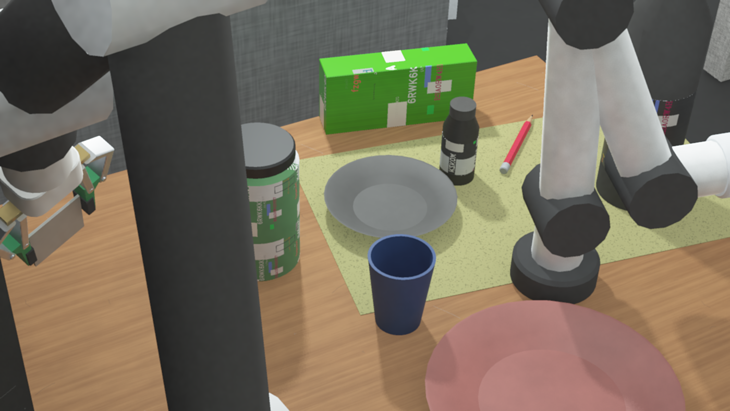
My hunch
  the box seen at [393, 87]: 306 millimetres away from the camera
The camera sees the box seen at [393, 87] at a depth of 1448 millimetres.
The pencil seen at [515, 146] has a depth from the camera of 1445 millimetres.
